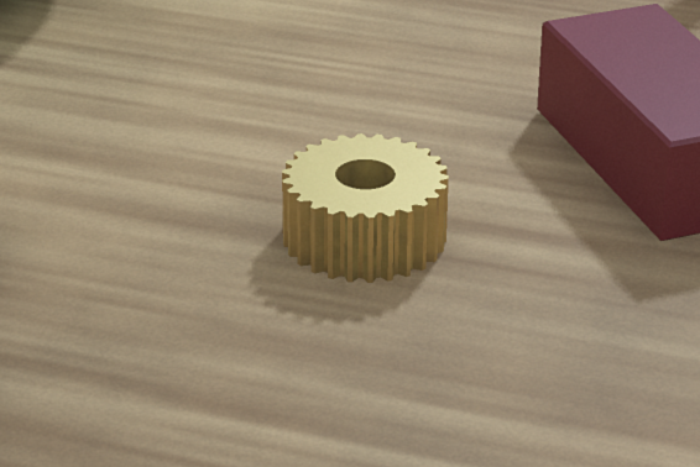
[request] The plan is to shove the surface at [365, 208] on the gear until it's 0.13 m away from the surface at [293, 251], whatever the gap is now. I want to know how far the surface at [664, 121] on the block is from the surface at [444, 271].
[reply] 0.048 m
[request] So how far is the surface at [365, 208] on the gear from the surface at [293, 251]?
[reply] 0.018 m
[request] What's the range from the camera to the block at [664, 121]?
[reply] 0.349 m
